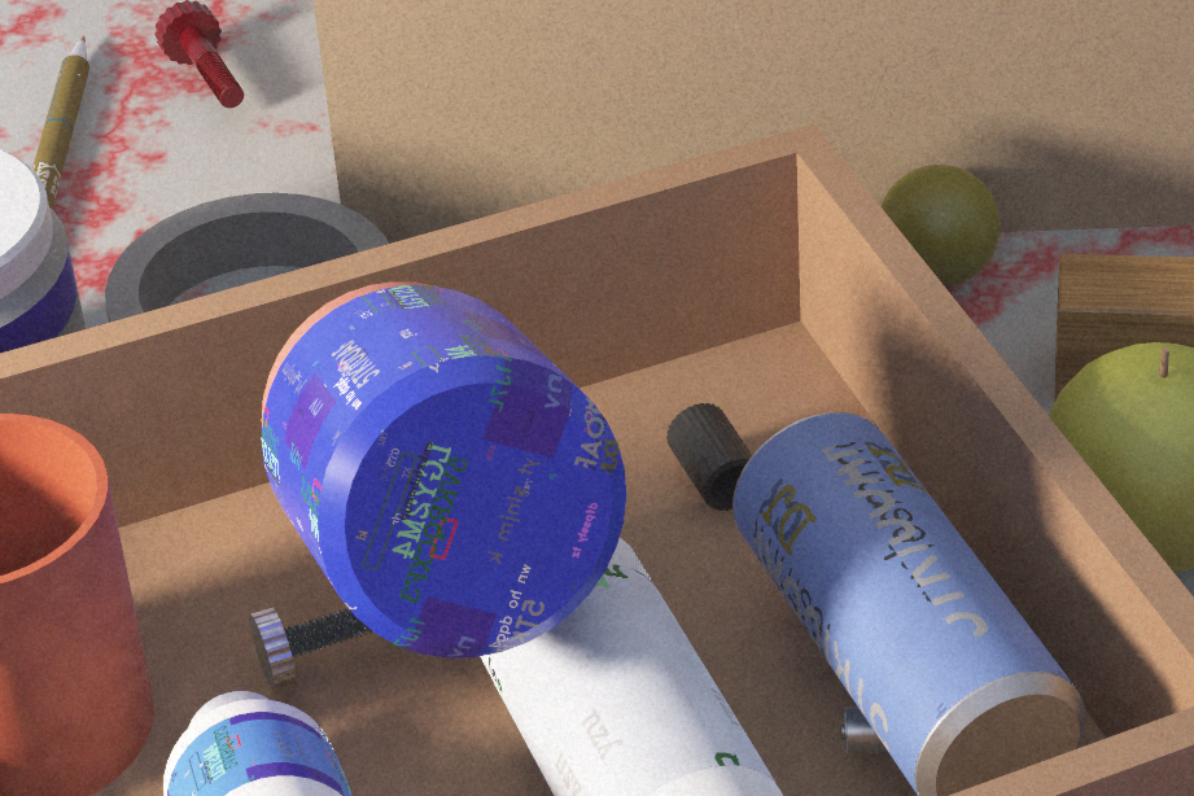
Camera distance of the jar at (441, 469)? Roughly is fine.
85 centimeters
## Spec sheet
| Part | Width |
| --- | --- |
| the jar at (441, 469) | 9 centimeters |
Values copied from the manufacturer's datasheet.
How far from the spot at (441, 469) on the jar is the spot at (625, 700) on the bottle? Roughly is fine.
9 centimeters
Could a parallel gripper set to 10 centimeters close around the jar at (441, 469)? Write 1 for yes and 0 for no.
1
